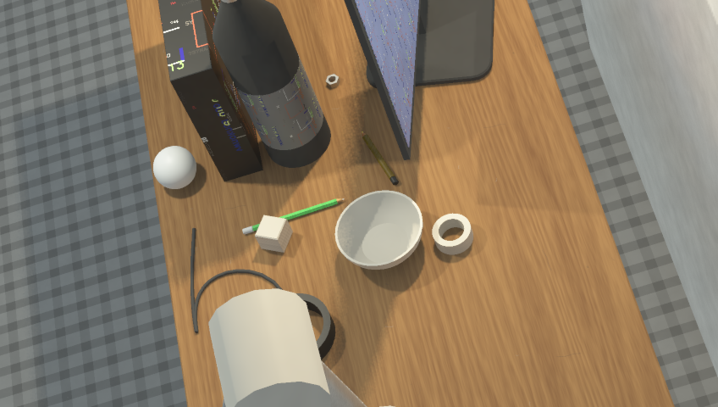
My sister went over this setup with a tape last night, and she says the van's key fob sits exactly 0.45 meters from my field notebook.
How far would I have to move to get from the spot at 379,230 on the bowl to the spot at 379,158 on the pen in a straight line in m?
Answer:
0.11 meters
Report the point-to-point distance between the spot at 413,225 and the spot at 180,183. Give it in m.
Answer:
0.32 meters
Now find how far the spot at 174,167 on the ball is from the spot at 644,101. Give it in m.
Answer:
0.79 meters
